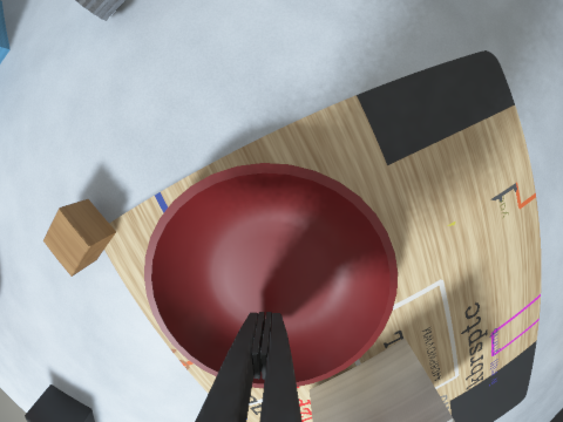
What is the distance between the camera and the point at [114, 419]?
13.9 cm
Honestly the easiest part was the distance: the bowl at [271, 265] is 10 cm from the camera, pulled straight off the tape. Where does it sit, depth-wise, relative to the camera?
10 cm
